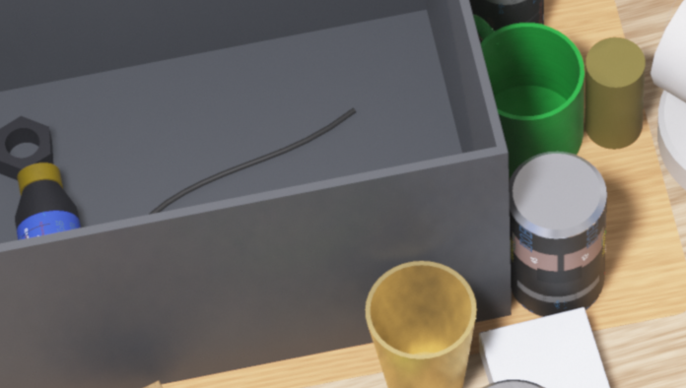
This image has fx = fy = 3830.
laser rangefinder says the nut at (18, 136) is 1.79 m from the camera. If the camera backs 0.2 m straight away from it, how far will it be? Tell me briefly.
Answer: That comes to 1.99 m.
